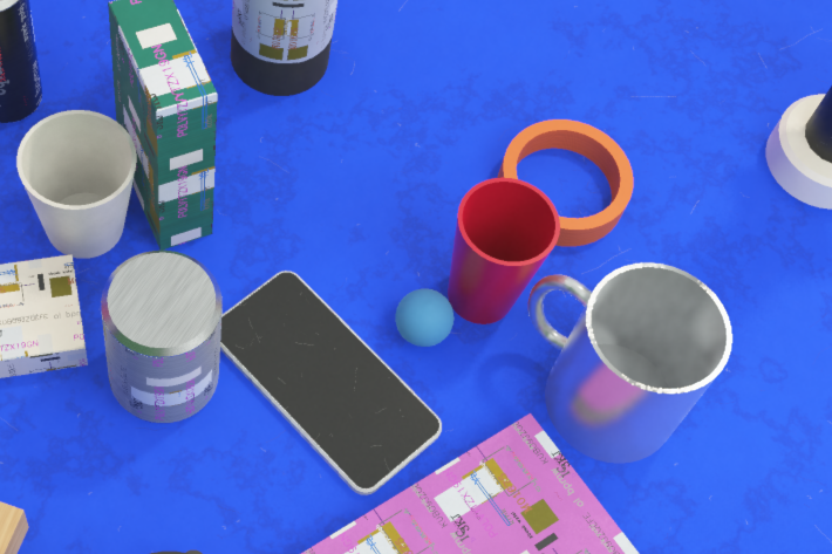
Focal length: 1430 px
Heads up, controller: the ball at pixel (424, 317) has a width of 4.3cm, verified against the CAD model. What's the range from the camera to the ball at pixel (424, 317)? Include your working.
Actual size ≈ 4.3 cm (your figure)
Edge pixels: (395, 317), (452, 317)
Size in pixels = 452 − 395 = 57 px
Depth = focal length × actual size ÷ size in pixels = 1430 × 4.3 ÷ 57 = 107.9 cm
